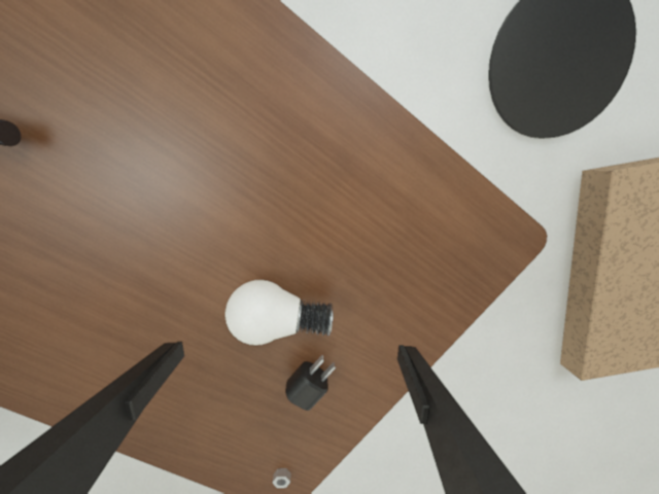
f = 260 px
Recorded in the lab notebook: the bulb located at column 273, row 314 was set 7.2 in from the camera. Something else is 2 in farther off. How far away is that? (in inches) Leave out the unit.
9.2

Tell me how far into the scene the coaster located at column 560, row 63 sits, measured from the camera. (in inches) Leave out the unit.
7.1

